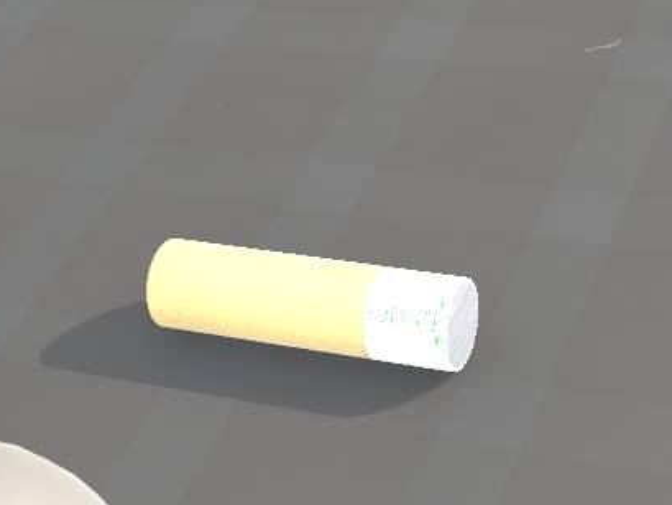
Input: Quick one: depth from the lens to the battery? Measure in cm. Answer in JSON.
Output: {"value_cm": 34.3}
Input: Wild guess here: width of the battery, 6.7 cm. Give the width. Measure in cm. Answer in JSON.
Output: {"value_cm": 1.7}
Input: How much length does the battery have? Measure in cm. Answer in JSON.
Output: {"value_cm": 6.7}
